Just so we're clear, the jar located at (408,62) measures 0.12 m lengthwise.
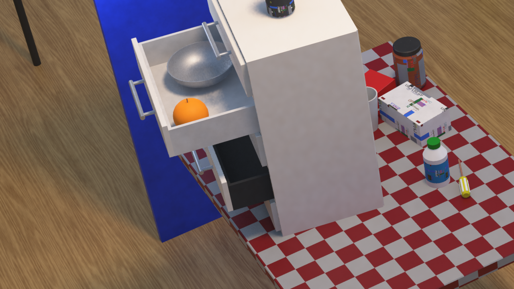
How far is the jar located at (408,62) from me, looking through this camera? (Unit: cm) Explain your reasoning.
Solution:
True size: about 12.0 cm (from the question)
Edges: (405, 36), (411, 83)
Size in the image = sqrt((411 - 405)^2 + (83 - 36)^2) = 47 px
Focal length: about 1500 px
Distance from the camera = focal length * true size / size in the image = 1500 * 12.0 / 47 = 383.0 cm
